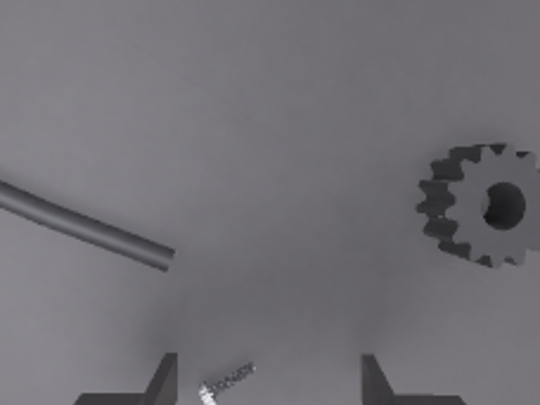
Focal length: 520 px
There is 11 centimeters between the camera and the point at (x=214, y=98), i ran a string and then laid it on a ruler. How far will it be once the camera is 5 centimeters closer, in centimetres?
6

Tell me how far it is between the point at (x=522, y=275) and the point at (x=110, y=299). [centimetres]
9.5

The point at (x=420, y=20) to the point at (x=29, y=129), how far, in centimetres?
8.8

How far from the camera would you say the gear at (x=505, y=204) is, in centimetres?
11.7

